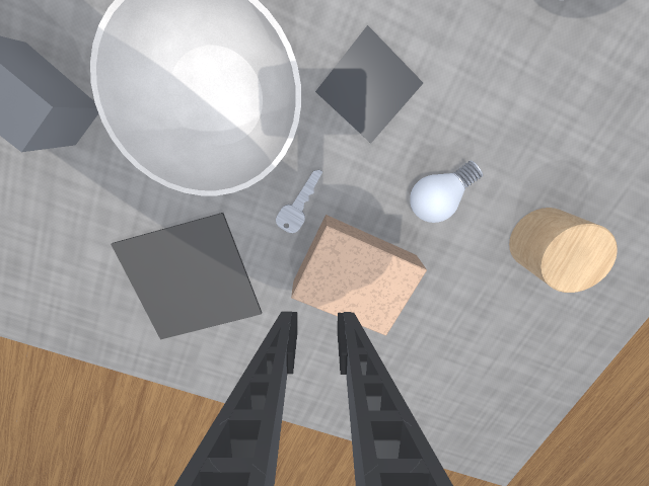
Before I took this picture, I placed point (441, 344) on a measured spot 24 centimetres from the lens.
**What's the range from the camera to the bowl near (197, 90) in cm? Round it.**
18 centimetres

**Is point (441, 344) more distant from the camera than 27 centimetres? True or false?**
false

